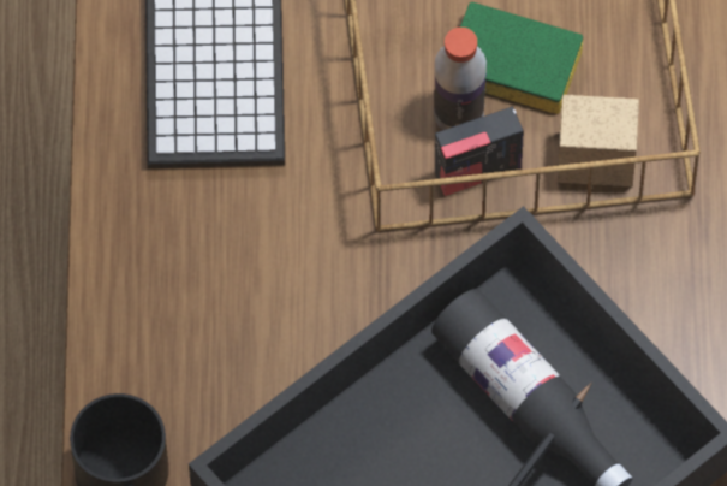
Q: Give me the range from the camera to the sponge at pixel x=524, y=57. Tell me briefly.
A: About 16.1 ft from the camera.
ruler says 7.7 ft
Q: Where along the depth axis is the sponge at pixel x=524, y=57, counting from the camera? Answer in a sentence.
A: That's 7.7 ft.
